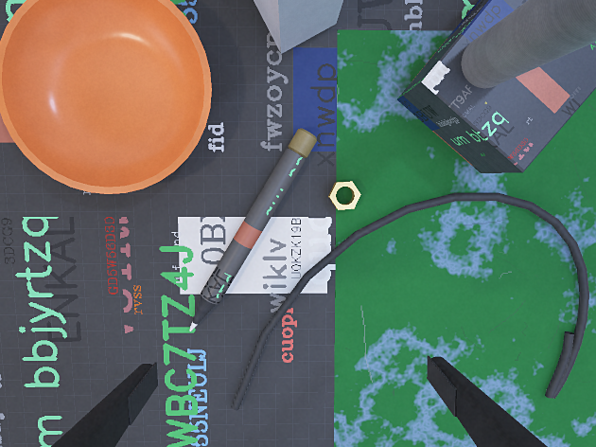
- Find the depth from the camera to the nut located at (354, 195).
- ~189 millimetres
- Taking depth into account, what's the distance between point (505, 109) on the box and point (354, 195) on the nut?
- ~71 millimetres
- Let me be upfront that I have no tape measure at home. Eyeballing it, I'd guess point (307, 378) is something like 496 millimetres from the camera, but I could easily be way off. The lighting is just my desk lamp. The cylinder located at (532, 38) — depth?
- ~110 millimetres
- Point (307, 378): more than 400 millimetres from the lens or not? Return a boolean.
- false
